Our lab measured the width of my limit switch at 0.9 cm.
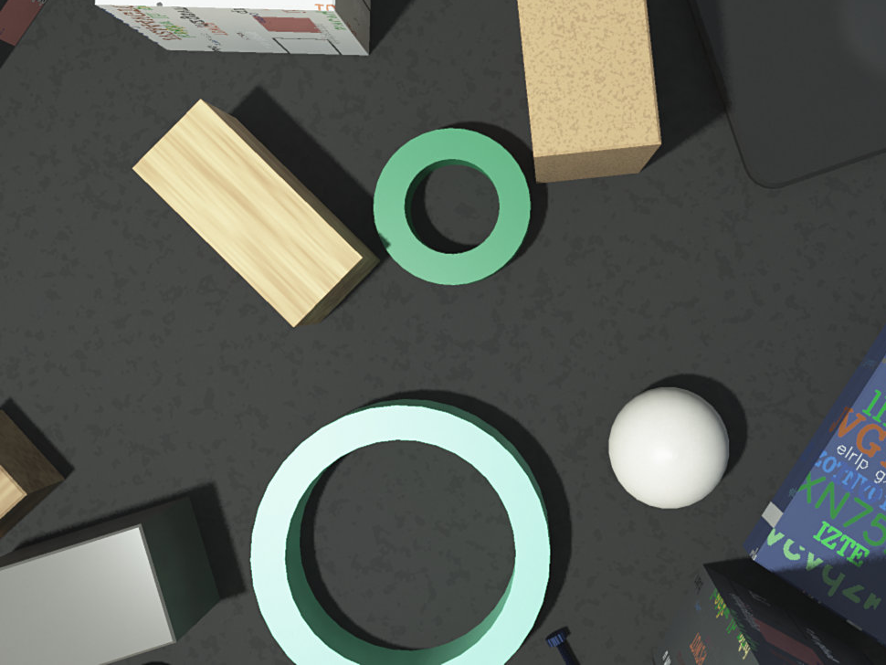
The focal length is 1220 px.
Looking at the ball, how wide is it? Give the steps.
Distance from the camera ≈ 39.6 cm
Endpoints: (609, 448), (728, 448)
Apparent span = 728 - 609 = 119 px
Actual span = distance from the camera · apparent span / focal length = 39.6 · 119 / 1220 = 3.9 cm
